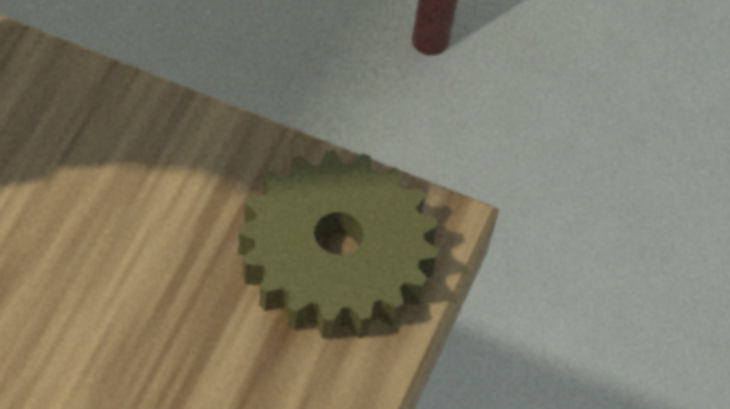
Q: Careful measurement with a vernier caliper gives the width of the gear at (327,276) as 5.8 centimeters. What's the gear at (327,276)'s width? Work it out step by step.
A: True size ≈ 5.8 cm (your figure)
No estimate is needed, so the answer is 5.8 cm.
